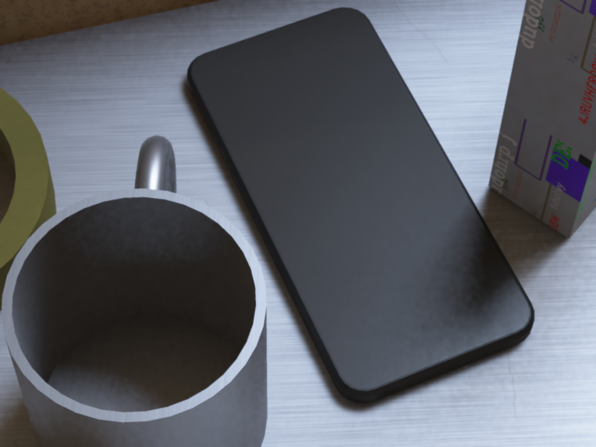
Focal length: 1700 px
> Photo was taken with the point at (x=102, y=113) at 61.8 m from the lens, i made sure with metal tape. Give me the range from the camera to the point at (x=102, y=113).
That 61.8 m doesn't fit this picture. I'd estimate 61.8 cm.
